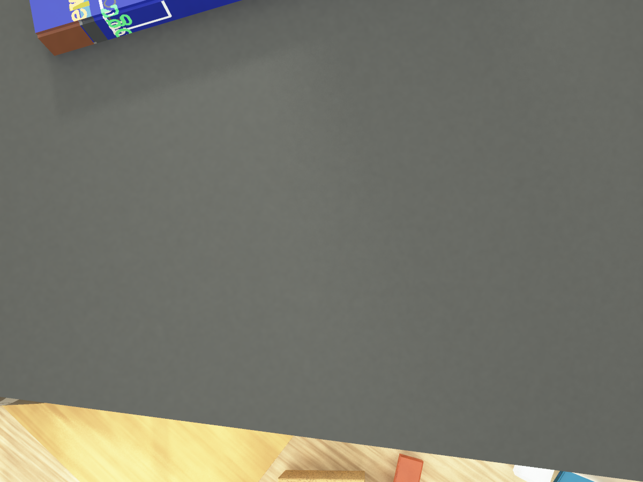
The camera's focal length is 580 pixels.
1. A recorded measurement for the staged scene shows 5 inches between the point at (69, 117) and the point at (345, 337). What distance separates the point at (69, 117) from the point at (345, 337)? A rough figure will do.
5 inches
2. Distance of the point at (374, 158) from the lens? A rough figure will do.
8 inches
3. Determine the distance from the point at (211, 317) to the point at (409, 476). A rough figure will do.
20 inches
